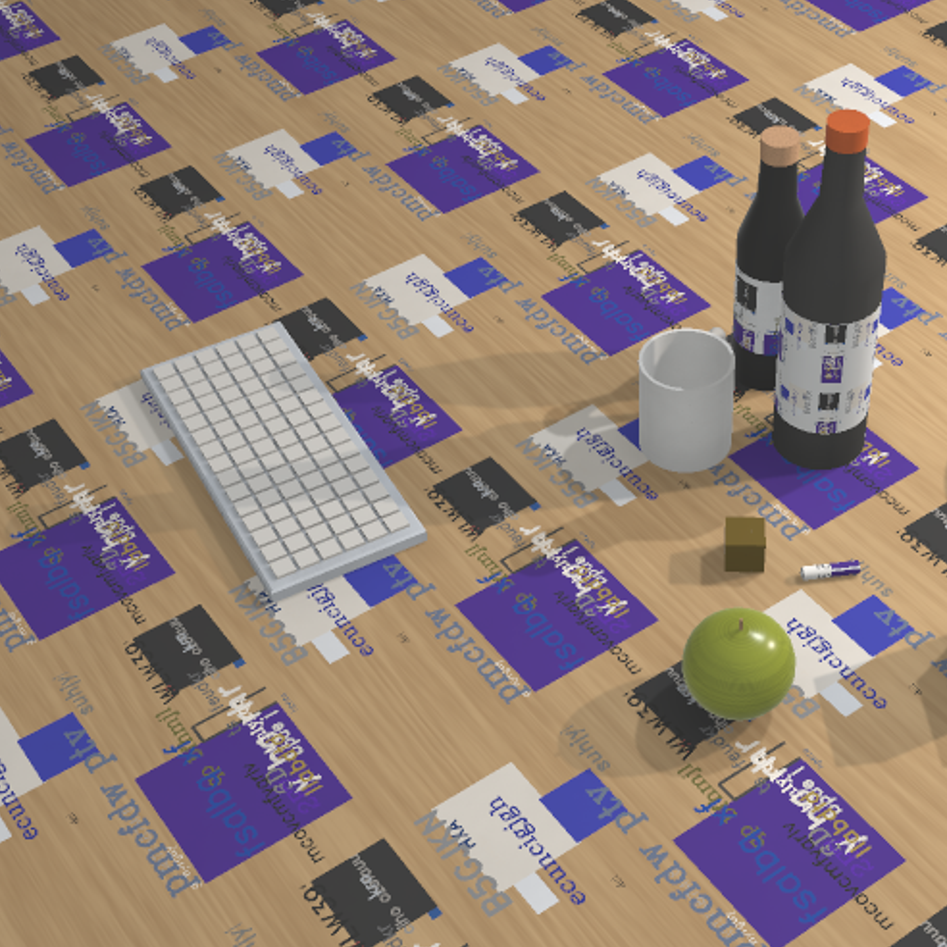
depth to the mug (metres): 1.36
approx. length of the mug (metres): 0.11
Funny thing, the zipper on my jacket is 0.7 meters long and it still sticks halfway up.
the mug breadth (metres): 0.07
